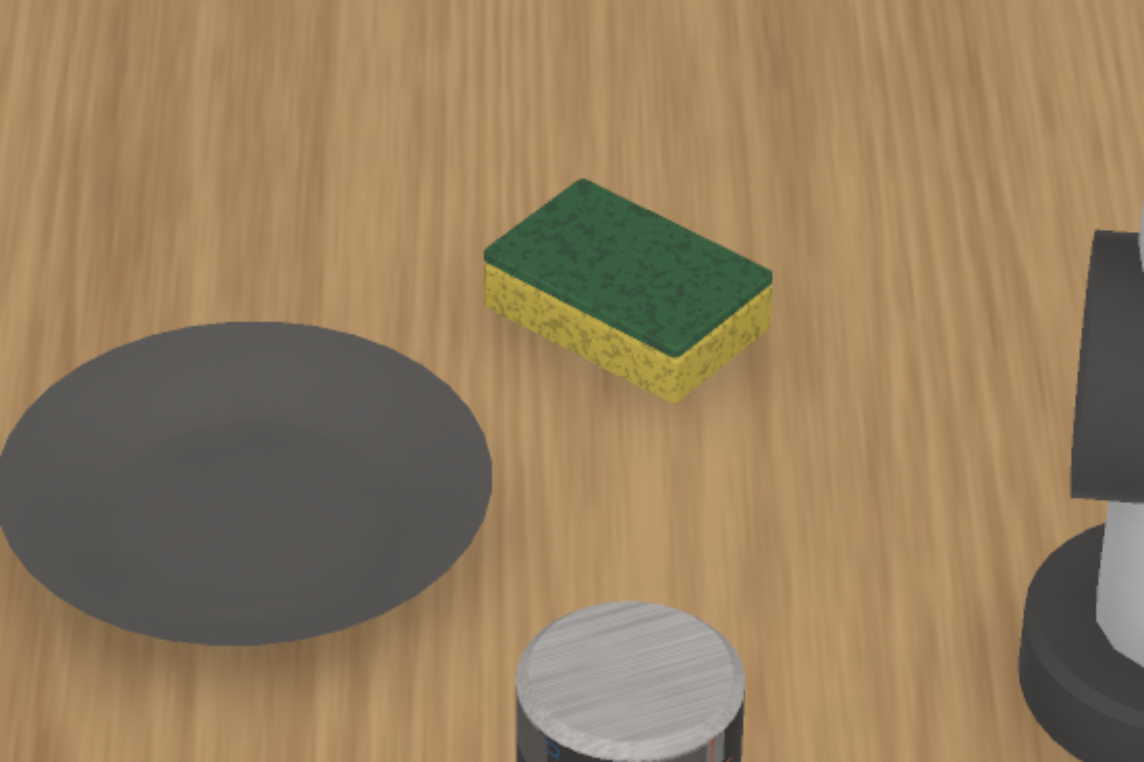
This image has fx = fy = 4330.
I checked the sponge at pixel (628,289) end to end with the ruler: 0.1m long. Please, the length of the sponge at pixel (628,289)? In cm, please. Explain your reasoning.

Real size ≈ 10.0 cm (as stated)
So the length is 10.0 cm.
